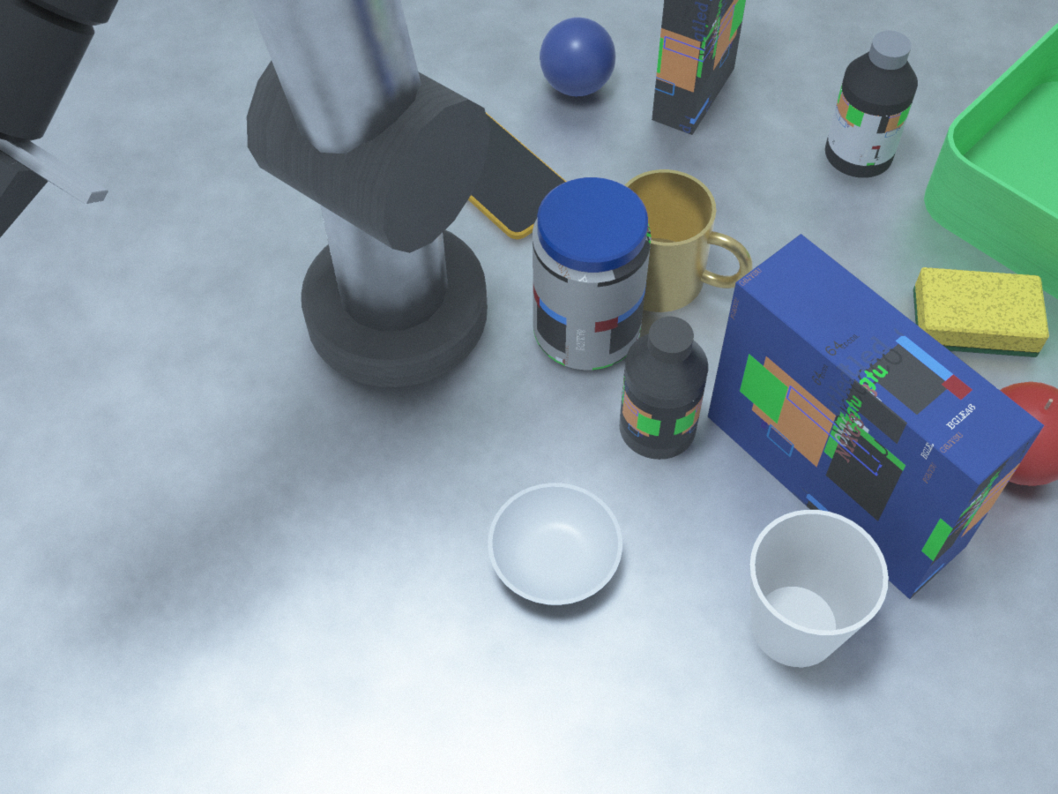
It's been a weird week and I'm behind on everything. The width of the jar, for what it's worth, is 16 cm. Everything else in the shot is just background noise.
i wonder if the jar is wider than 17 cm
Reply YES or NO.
NO.
